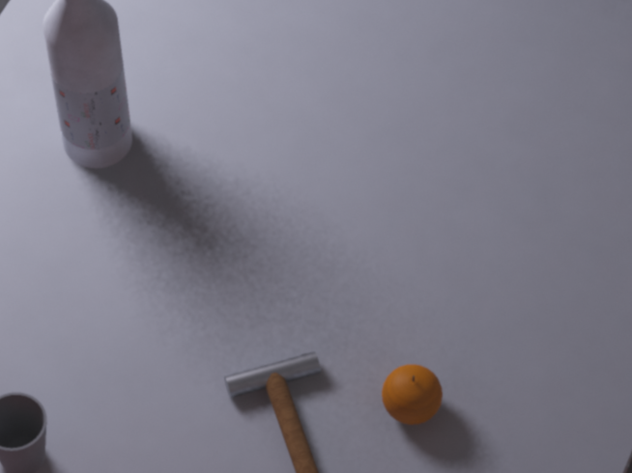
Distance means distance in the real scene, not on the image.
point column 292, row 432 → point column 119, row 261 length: 0.33 m.
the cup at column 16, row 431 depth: 2.37 m.
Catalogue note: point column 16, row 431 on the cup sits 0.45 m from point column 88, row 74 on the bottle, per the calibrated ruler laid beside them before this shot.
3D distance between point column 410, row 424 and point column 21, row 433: 0.47 m.
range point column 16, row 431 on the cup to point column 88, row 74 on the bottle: 0.45 m.
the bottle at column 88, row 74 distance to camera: 2.57 m.
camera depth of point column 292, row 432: 2.49 m.
